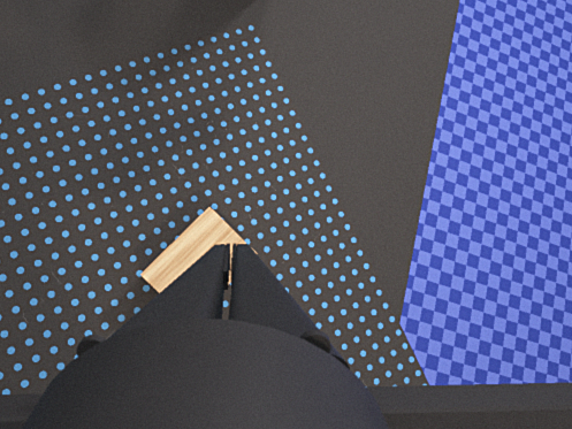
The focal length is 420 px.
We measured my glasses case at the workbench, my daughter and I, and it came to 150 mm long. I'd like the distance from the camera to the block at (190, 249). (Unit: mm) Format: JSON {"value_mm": 253}
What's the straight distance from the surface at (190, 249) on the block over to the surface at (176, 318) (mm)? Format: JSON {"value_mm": 170}
